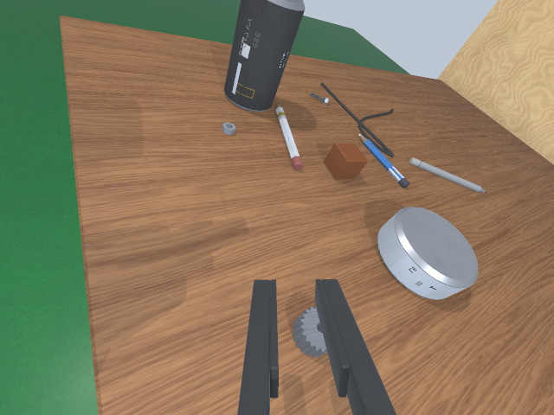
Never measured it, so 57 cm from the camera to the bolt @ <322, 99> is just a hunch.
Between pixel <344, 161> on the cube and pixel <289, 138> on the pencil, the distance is 7 cm.
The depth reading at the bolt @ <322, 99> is 42 cm.
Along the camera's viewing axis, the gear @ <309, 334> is 17 cm out.
